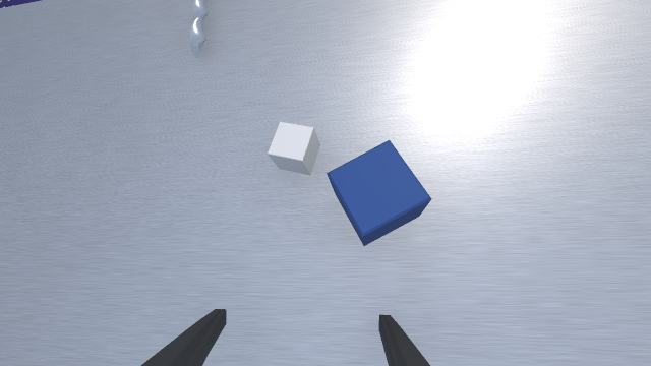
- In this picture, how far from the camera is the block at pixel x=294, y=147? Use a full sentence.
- Along the camera's viewing axis, the block at pixel x=294, y=147 is 127 millimeters out.
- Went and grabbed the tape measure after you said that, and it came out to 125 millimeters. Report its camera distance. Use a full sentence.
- In camera coordinates, the block at pixel x=294, y=147 has a depth of 125 millimeters.
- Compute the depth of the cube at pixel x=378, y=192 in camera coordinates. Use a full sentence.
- The depth of the cube at pixel x=378, y=192 is 99 millimeters.
